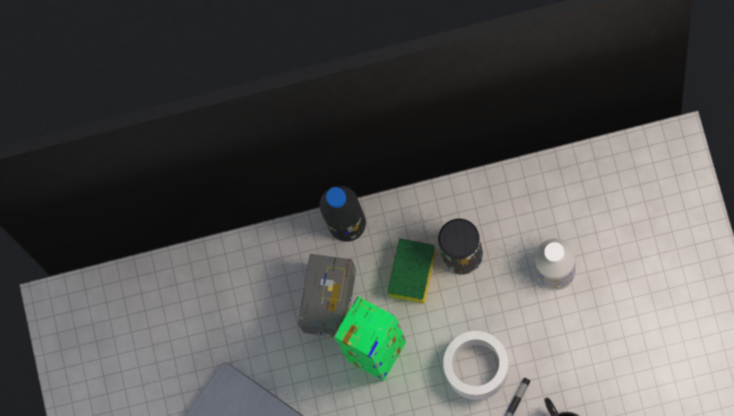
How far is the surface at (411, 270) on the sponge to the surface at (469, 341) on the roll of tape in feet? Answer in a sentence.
The 3D distance between the surface at (411, 270) on the sponge and the surface at (469, 341) on the roll of tape comes to 0.5 feet.

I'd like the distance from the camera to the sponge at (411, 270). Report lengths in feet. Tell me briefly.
The depth of the sponge at (411, 270) is 13.3 feet.

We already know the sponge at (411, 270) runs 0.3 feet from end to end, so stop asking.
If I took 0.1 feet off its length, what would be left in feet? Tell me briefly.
That comes to 0.2 feet.

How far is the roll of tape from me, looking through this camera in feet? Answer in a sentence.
In camera coordinates, the roll of tape has a depth of 12.5 feet.

